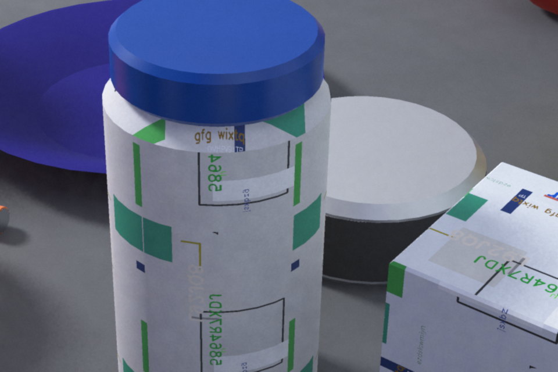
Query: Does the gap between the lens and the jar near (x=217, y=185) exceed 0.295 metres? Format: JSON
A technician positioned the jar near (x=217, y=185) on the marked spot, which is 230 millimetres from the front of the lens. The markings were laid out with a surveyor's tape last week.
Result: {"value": false}
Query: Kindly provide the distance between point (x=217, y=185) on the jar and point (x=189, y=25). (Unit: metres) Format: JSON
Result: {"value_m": 0.032}
